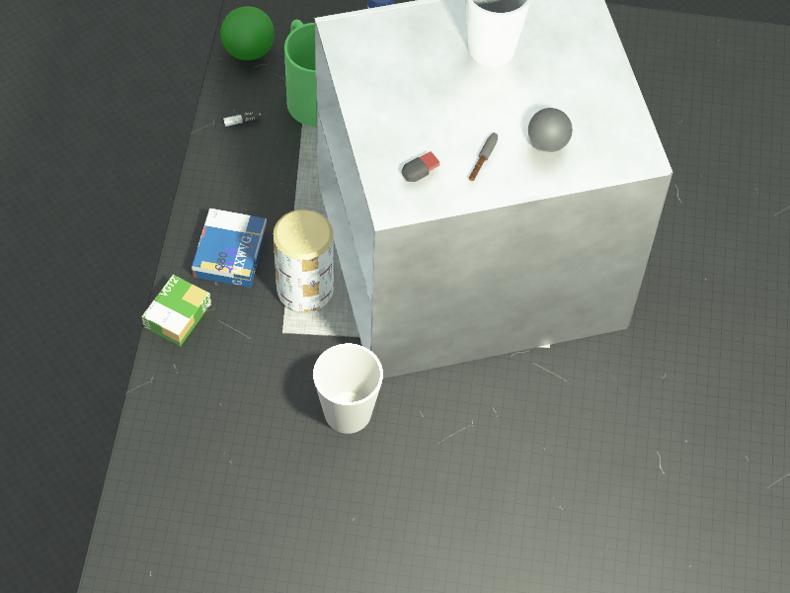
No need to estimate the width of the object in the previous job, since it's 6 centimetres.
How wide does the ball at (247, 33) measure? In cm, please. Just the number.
6
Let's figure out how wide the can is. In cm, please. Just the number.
6
